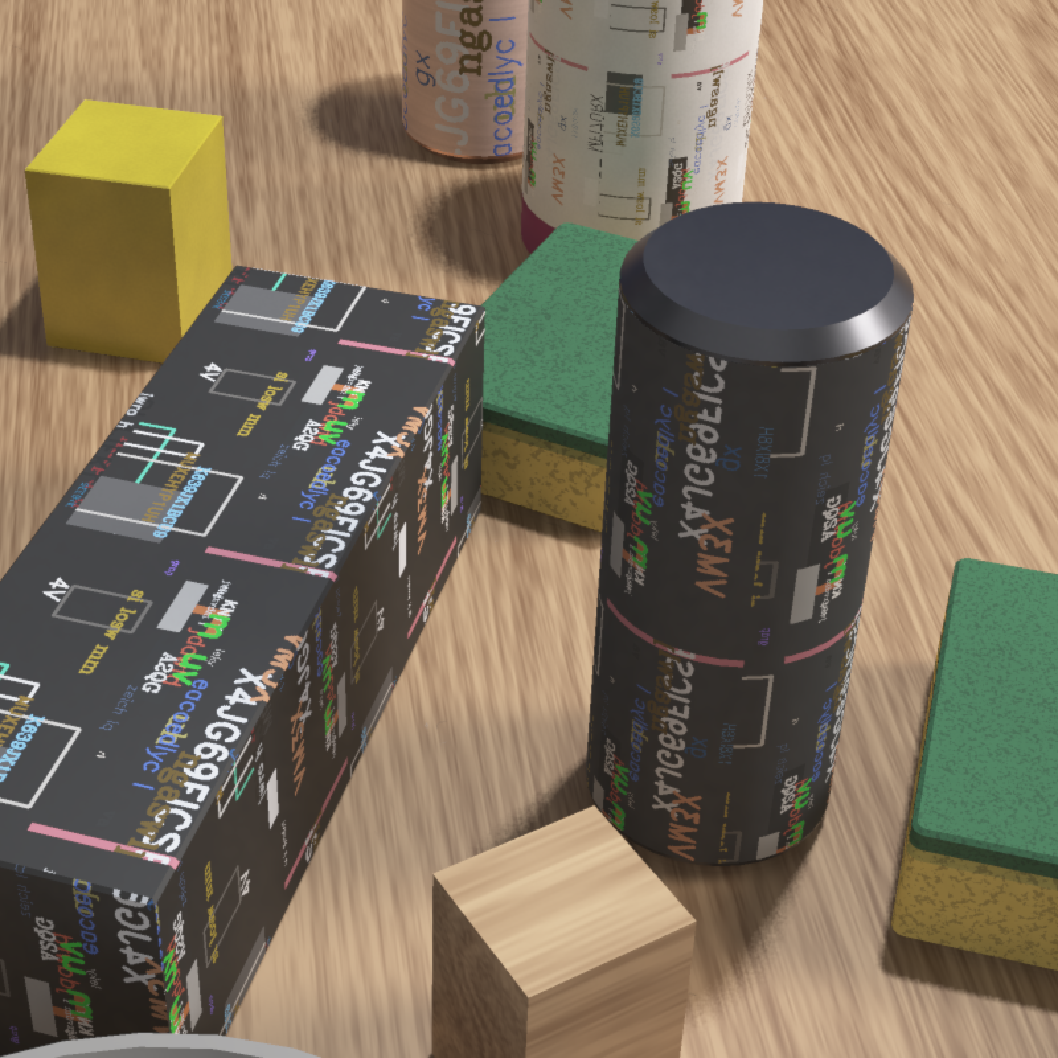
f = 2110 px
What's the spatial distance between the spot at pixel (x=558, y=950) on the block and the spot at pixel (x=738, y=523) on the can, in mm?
about 84 mm
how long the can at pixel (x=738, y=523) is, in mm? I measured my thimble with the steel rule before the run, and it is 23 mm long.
about 138 mm
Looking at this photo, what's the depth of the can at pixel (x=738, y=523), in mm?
about 385 mm
